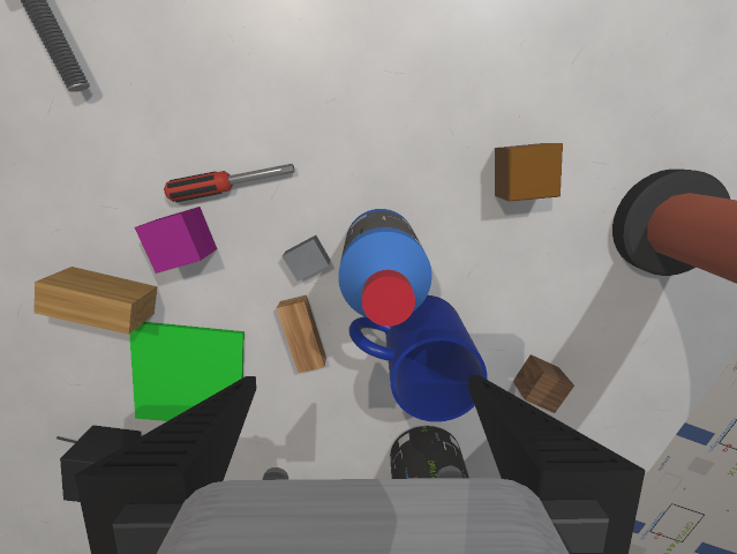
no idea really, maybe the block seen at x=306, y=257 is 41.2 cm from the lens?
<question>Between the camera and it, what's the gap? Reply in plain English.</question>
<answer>Around 35.5 cm.</answer>
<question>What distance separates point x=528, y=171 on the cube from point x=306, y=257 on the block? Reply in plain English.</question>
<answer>Close to 19 cm.</answer>
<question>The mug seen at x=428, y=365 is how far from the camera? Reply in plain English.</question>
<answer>Roughly 40 cm from the viewpoint.</answer>
